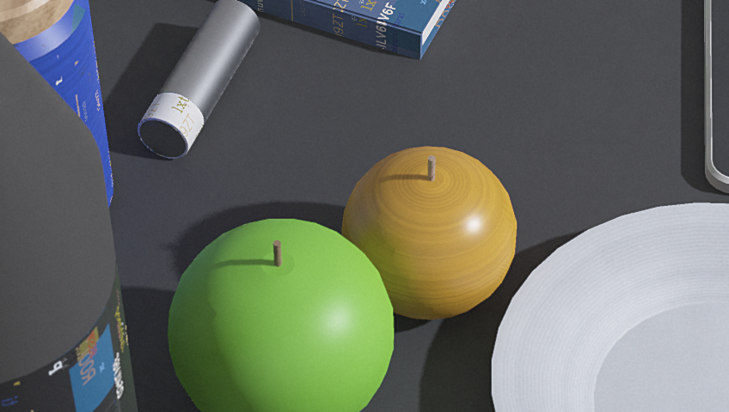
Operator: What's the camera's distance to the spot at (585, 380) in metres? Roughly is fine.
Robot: 0.71 m
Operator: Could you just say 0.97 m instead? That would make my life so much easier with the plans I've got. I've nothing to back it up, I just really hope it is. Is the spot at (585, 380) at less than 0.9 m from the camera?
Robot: Yes
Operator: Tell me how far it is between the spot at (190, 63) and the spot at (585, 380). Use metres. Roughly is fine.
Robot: 0.2 m
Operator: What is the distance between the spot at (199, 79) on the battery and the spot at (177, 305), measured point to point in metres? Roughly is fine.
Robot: 0.14 m
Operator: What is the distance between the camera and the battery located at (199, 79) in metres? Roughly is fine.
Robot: 0.78 m
